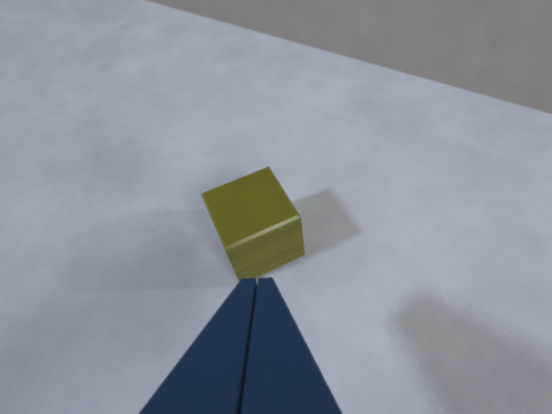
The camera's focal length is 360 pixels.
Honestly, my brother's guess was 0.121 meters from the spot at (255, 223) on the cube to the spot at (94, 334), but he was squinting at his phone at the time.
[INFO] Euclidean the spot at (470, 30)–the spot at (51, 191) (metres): 0.58
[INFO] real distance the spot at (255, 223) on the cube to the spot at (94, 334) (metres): 0.102
